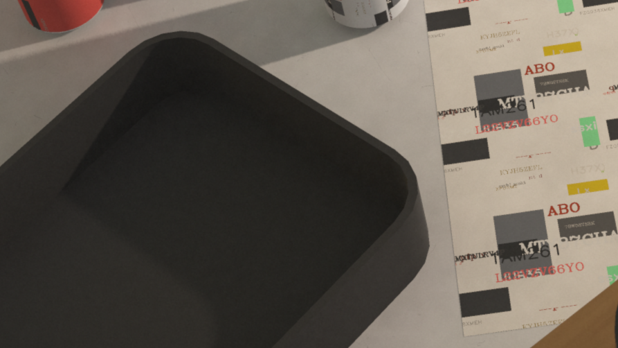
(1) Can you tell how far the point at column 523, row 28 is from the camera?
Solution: About 122.6 centimeters
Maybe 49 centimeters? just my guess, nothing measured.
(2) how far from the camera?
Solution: About 122.6 centimeters
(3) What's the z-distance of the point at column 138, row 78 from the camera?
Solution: About 121.3 centimeters
